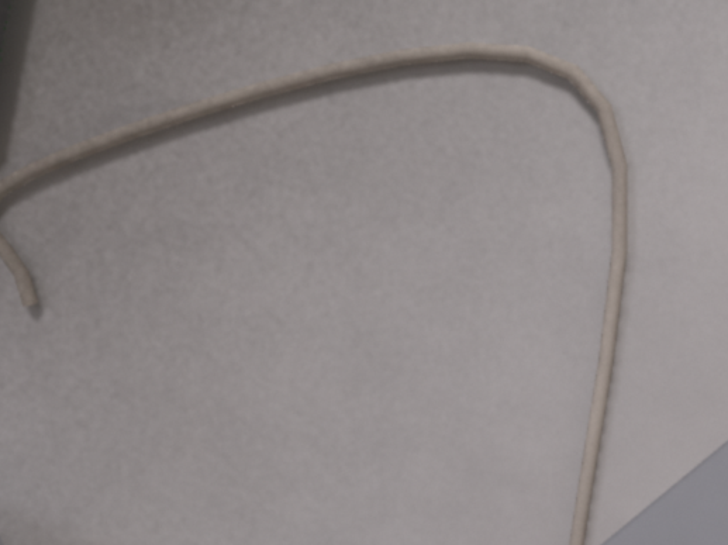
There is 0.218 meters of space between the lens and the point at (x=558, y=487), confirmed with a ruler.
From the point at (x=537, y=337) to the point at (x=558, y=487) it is 0.045 meters.
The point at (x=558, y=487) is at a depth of 0.218 meters.
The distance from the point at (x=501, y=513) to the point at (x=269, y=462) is 0.068 meters.
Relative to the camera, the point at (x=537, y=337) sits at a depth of 0.211 meters.
